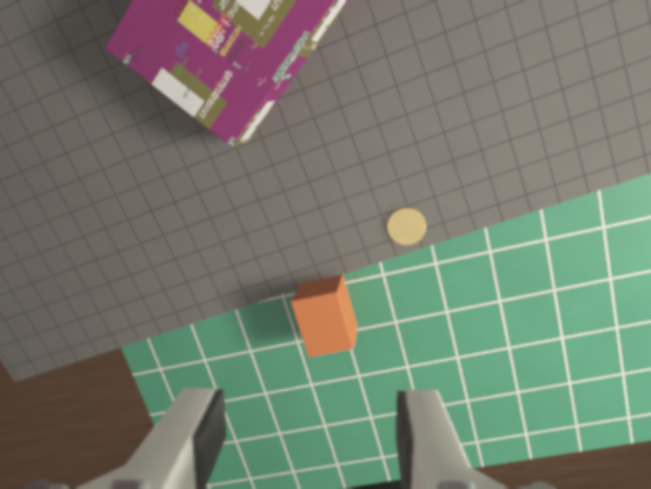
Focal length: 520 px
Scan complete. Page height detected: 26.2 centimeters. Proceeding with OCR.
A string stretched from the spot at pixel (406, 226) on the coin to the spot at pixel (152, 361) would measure 21 centimeters.
